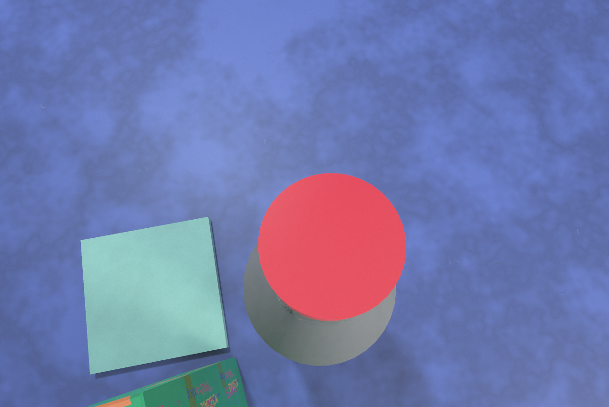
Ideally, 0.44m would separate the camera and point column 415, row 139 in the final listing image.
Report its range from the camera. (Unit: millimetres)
349 millimetres

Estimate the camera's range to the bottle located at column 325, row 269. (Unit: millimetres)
95 millimetres

